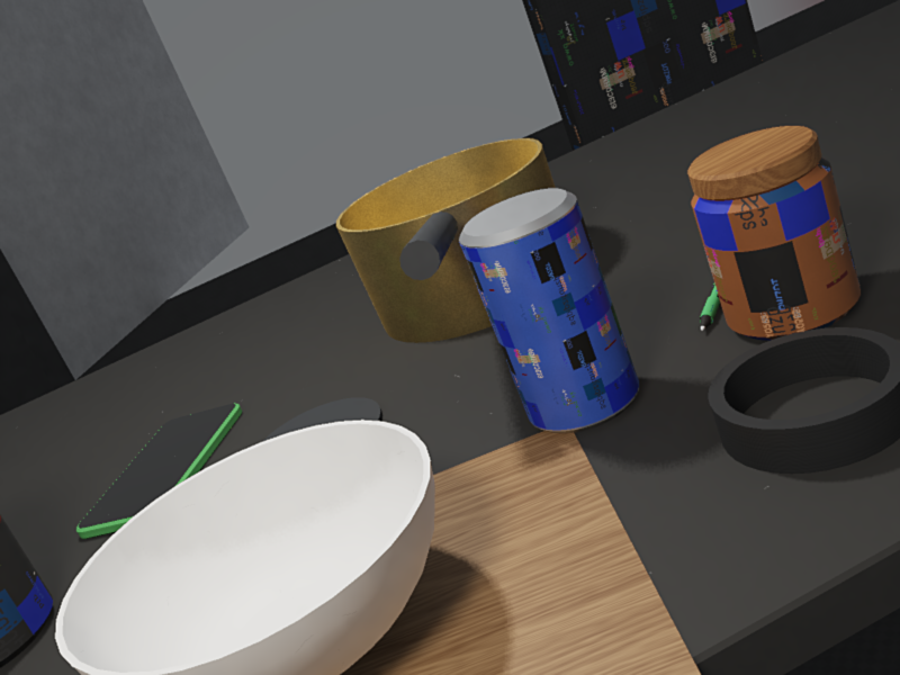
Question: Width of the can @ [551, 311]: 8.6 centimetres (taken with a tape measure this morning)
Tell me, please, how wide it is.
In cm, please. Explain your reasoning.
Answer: True size = 8.6 cm, as given
So the width is 8.6 cm.
